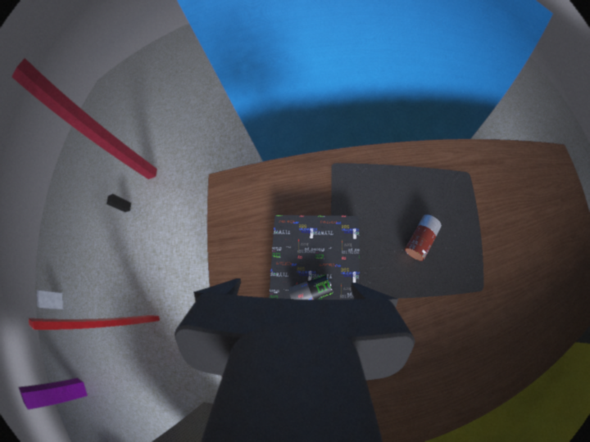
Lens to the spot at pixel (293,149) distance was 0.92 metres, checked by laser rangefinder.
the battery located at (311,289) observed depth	0.26 metres
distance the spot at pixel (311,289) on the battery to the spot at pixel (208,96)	2.073 metres
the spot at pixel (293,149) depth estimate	0.92 metres
